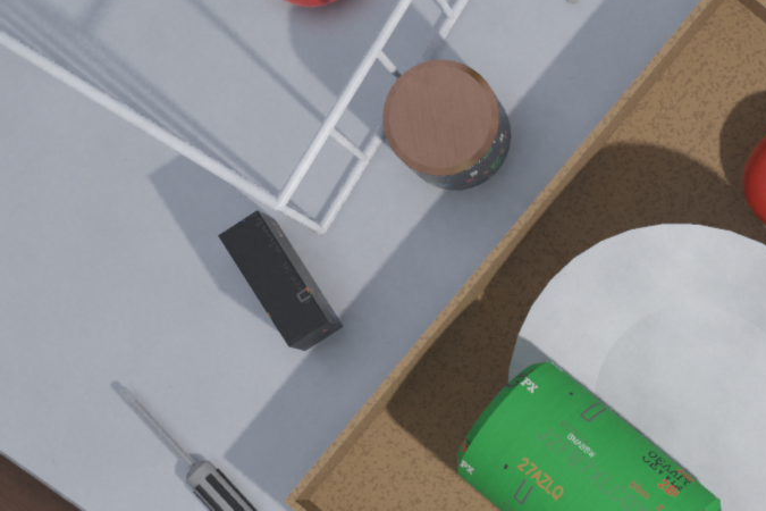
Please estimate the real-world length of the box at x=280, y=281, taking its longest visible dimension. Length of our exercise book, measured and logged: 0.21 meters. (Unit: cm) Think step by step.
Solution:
Depth ≈ 211.9 cm
Endpoints: (241, 219), (319, 341)
Span in pixels = sqrt((319 - 241)^2 + (341 - 219)^2) = 145 px
Focal length ≈ 3680 px
Physical span = depth * span in pixels / focal length = 211.9 * 145 / 3680 = 8.3 cm
